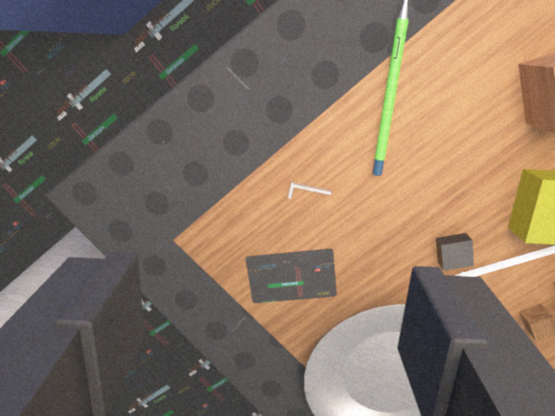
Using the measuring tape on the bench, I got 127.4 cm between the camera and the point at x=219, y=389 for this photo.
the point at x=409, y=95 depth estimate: 36.3 cm.
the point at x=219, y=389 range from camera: 127.4 cm.
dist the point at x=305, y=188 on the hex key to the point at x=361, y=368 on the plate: 21.3 cm.
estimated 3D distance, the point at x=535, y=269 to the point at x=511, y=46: 21.3 cm.
